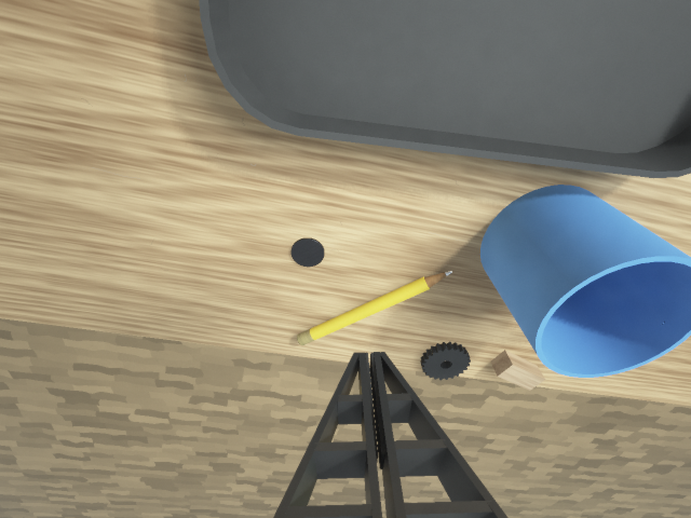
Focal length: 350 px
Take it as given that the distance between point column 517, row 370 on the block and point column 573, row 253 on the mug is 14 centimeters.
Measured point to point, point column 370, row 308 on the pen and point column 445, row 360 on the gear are 8 centimeters apart.
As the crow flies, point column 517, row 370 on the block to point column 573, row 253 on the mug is 14 centimeters.
